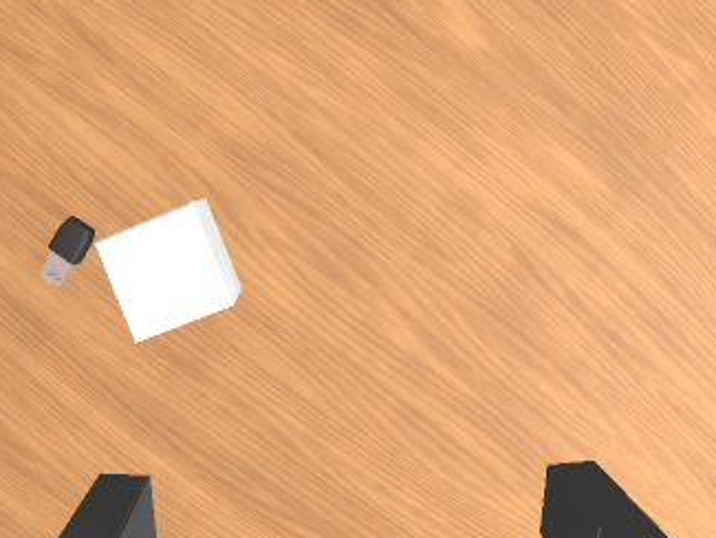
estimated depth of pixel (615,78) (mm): 338
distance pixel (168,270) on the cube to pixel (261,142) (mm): 82
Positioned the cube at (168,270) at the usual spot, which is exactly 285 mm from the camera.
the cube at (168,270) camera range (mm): 285
